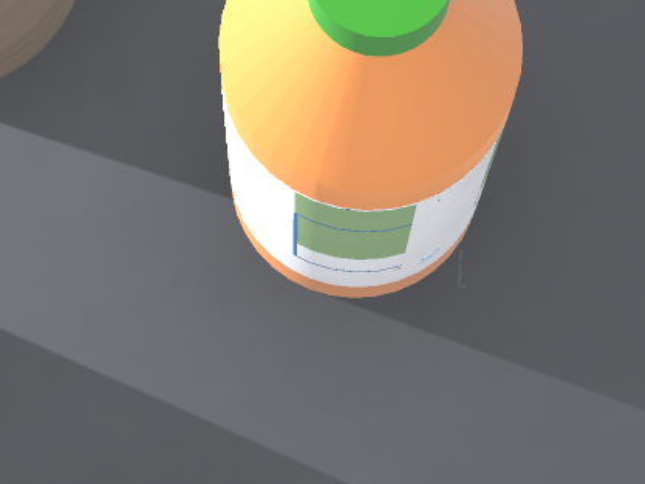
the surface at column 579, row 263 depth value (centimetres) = 61.7
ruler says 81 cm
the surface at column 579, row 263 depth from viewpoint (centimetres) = 81
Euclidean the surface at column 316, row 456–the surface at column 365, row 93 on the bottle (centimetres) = 20.5
